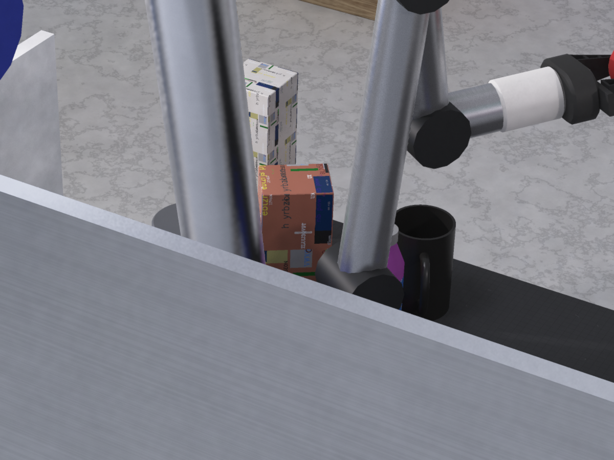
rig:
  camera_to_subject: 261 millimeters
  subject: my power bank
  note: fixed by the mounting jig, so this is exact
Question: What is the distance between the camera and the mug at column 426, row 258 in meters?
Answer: 1.95 m

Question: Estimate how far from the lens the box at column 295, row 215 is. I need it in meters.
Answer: 2.01 m

